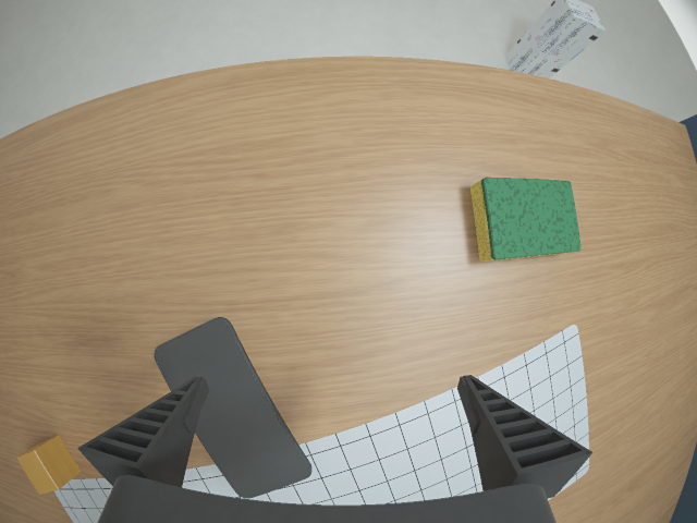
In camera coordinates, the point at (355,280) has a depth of 10.2 inches.
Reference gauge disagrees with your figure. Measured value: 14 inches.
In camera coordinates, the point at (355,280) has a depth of 14 inches.
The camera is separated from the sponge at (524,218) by 13.5 inches.
